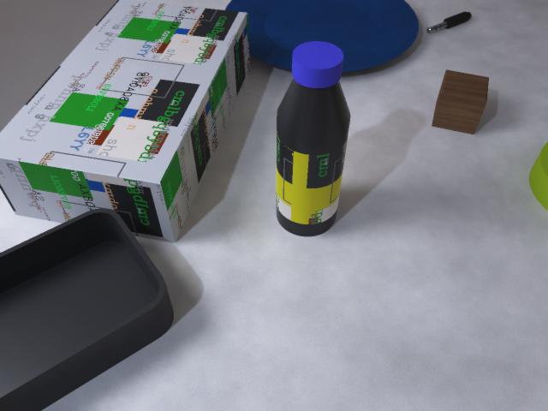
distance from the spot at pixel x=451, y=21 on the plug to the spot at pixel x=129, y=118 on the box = 0.4 metres
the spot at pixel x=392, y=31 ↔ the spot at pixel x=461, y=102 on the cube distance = 0.17 metres
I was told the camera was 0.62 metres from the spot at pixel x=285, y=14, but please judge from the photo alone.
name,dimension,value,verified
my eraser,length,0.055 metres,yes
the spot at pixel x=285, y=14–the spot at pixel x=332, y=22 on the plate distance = 0.06 metres
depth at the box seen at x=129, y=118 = 0.38 metres
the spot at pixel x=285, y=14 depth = 0.61 metres
